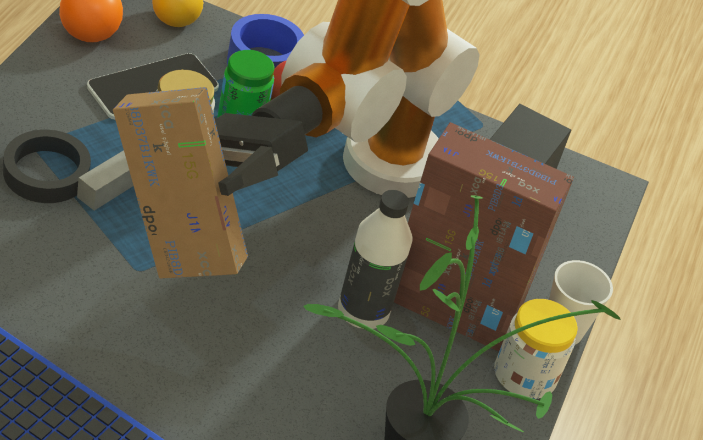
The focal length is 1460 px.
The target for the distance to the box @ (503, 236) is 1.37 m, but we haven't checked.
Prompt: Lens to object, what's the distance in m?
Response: 1.56 m

